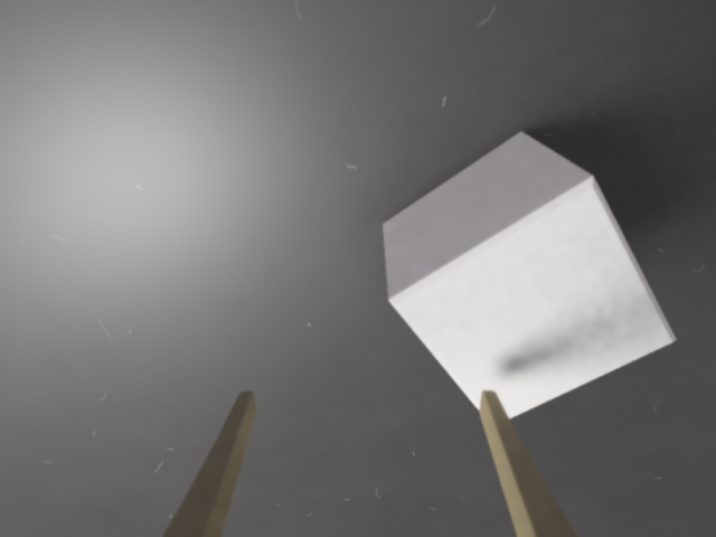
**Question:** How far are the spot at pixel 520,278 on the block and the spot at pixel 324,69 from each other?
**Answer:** Roughly 3.3 in.

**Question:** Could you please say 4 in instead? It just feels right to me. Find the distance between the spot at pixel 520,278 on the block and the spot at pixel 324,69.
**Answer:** Roughly 3.3 in.

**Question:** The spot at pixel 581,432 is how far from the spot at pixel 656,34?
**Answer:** Roughly 6.4 in.

